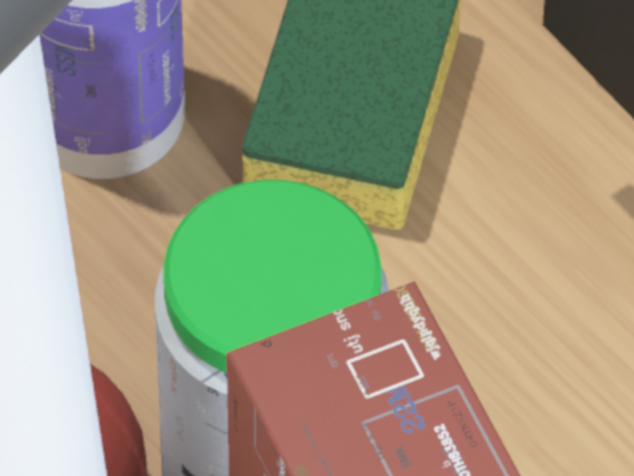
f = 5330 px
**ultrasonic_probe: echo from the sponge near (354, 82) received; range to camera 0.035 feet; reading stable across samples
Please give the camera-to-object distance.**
It looks closer to 6 feet, so I'd double-check that 0.035 feet.

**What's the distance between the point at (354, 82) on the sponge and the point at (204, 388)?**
About 0.7 feet.

